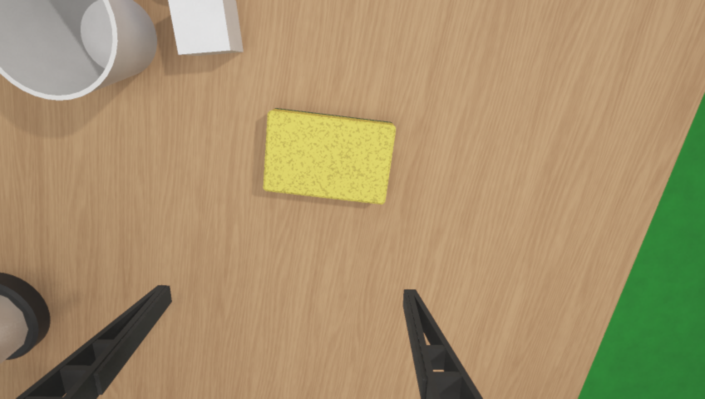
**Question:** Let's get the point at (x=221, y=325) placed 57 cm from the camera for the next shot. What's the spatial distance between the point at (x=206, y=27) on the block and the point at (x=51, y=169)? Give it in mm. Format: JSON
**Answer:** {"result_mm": 208}

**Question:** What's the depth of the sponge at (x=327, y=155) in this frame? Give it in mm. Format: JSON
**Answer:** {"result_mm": 355}

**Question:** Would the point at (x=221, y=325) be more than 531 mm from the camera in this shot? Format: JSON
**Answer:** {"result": false}

